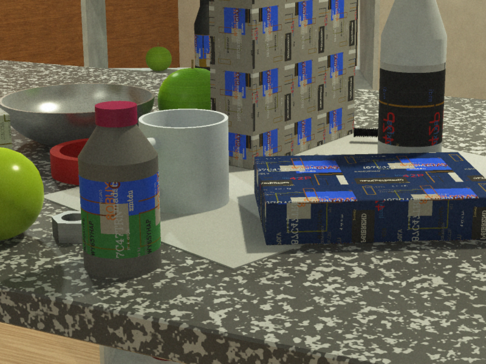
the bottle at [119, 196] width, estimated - 56 mm
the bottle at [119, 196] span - 127 mm
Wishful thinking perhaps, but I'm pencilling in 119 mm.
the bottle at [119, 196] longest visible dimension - 127 mm
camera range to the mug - 845 mm
